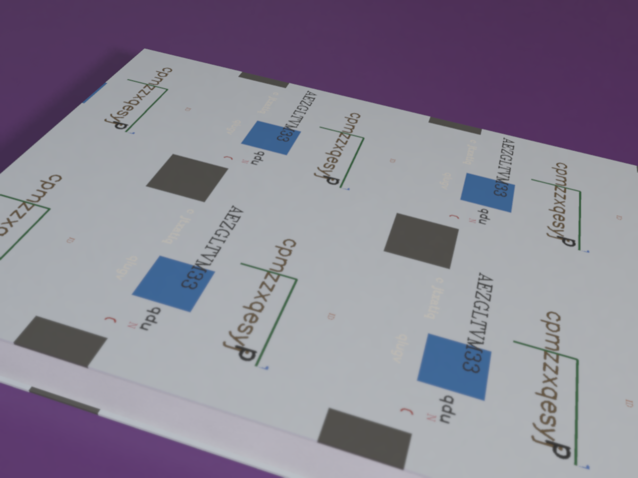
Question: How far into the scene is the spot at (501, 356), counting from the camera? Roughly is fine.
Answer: Approx. 8 inches.

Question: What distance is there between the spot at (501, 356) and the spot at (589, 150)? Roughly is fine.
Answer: Approx. 7 inches.

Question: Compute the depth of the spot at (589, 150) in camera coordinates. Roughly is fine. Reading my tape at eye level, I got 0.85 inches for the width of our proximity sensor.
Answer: Approx. 13 inches.

